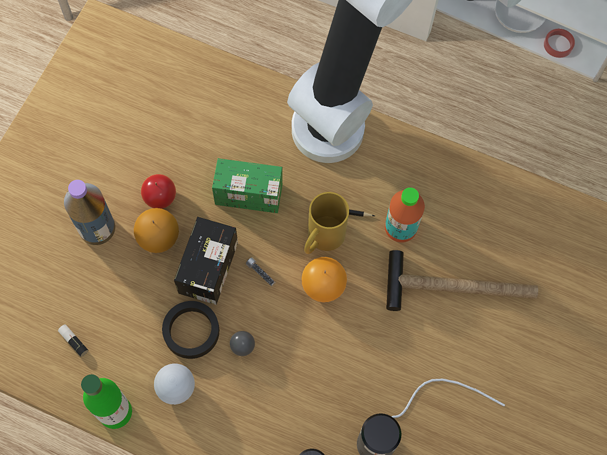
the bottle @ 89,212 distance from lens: 1.72 meters
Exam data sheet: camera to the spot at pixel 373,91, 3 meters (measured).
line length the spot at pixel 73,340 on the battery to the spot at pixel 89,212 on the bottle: 0.23 meters
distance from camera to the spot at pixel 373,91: 3 meters
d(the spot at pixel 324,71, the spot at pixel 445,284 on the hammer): 0.44 meters
